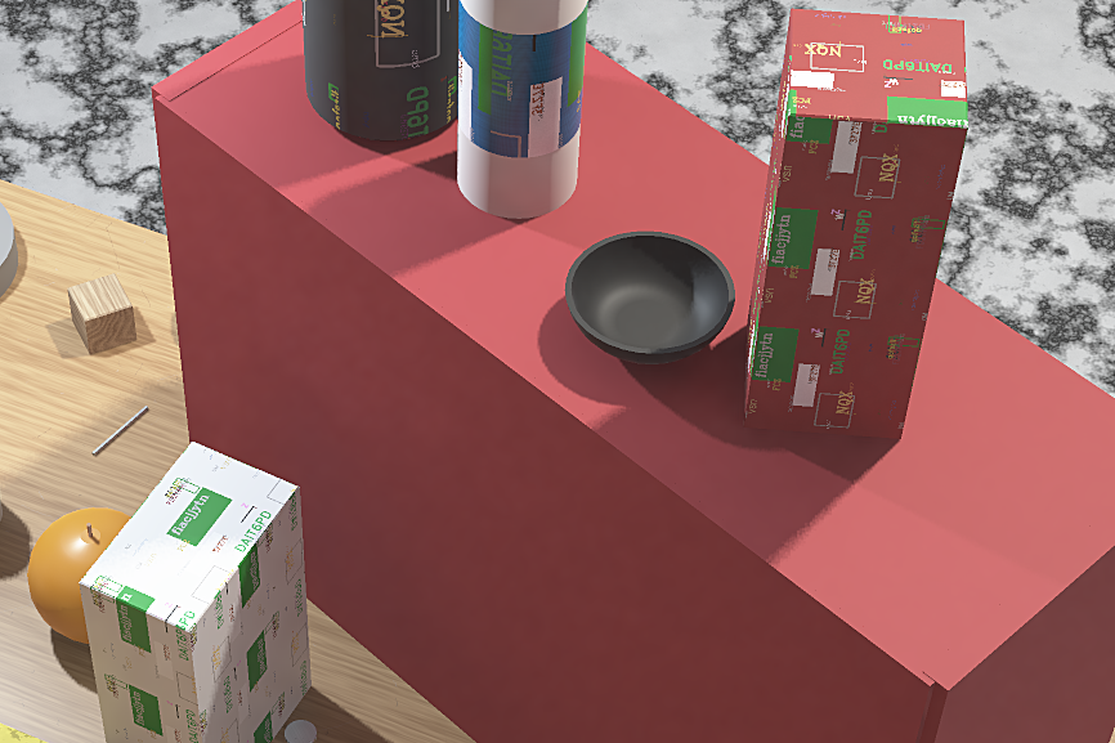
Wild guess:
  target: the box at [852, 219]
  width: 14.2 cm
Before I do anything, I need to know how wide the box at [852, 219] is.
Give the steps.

Depth: about 112.5 cm
Opposite edges: (762, 210), (943, 236)
Size in the image = sqrt((943 - 762)^2 + (236 - 210)^2) = 183 px
Focal length: about 2650 px
Real size = depth * size in the image / focal length = 112.5 * 183 / 2650 = 7.8 cm
